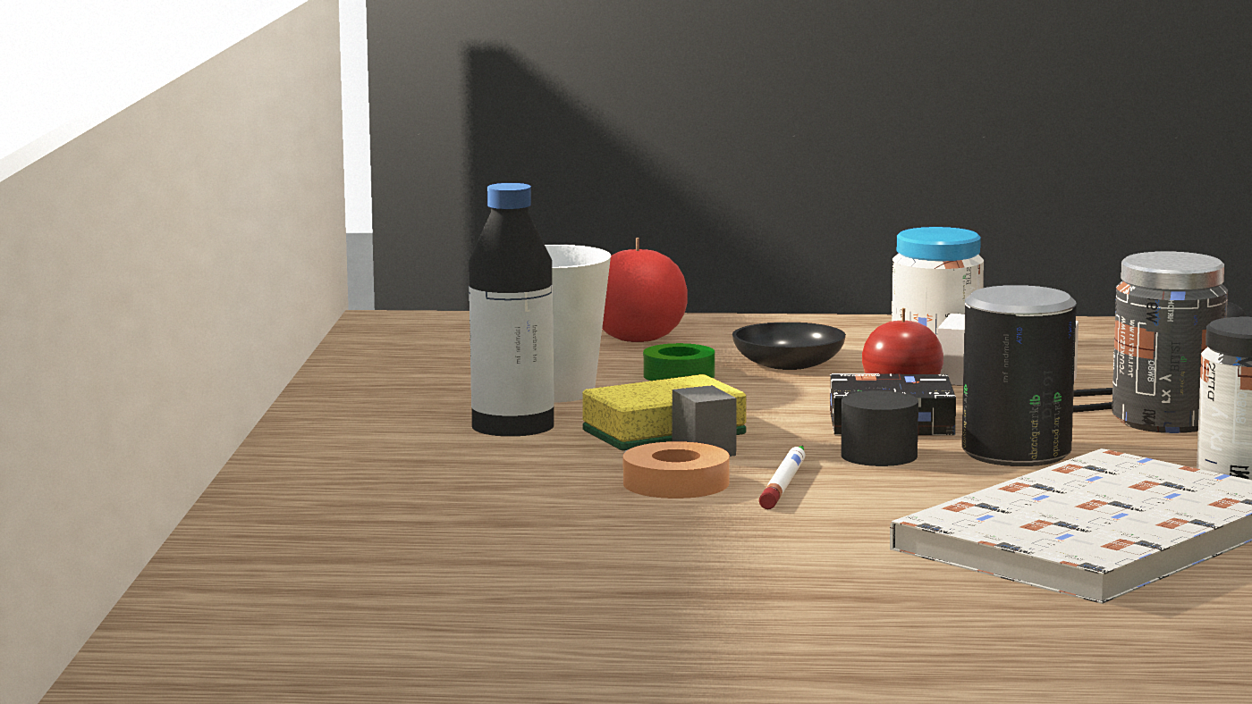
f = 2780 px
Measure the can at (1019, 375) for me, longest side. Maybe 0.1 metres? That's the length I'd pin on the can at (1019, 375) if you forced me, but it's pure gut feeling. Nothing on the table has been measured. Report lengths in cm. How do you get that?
Distance ≈ 186.1 cm
Endpoints: (1015, 466), (1021, 285)
Apparent size = √((1021 − 1015)² + (466 − 285)²) = 181 px
Real size = distance × apparent size ÷ focal length = 186.1 × 181 ÷ 2780 = 12.1 cm
